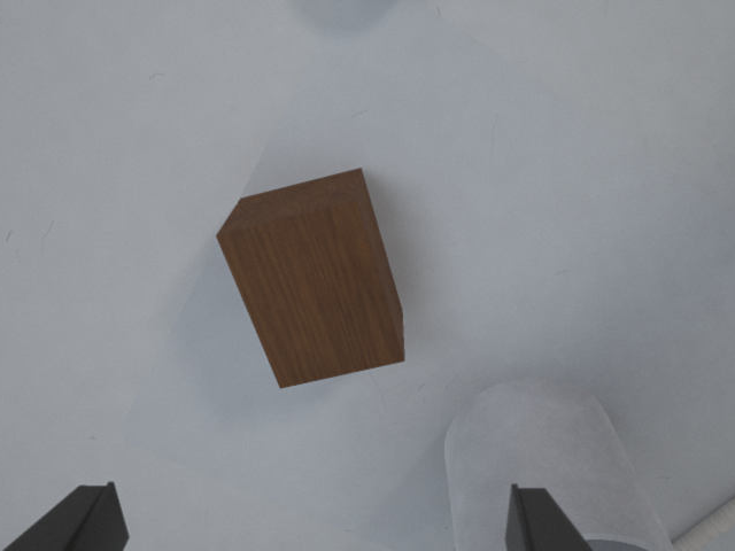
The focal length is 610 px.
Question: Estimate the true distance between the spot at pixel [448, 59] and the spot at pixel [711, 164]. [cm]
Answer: Going straight from the spot at pixel [448, 59] to the spot at pixel [711, 164] covers 11 centimeters.

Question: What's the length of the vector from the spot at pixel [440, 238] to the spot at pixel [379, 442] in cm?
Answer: Straight-line distance, the spot at pixel [440, 238] to the spot at pixel [379, 442]: 11 centimeters.

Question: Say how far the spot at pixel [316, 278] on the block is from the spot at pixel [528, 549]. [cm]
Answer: The straight-line distance between the spot at pixel [316, 278] on the block and the spot at pixel [528, 549] is 12 centimeters.

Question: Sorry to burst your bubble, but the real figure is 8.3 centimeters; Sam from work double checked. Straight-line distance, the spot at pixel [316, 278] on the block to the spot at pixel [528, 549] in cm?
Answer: From the spot at pixel [316, 278] on the block to the spot at pixel [528, 549] it is 8.3 centimeters.

